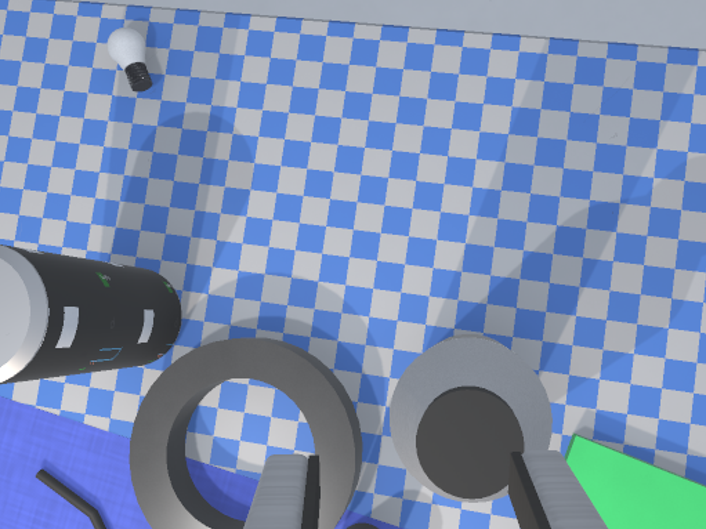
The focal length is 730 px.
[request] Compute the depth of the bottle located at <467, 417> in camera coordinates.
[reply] around 20.3 centimetres
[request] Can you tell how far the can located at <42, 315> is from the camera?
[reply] around 26.6 centimetres
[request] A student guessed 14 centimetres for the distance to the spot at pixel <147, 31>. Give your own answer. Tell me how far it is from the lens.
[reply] around 41.1 centimetres
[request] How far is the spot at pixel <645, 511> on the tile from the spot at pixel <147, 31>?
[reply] around 36.2 centimetres
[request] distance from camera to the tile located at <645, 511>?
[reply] around 34.1 centimetres
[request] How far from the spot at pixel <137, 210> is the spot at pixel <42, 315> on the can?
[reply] around 14.7 centimetres
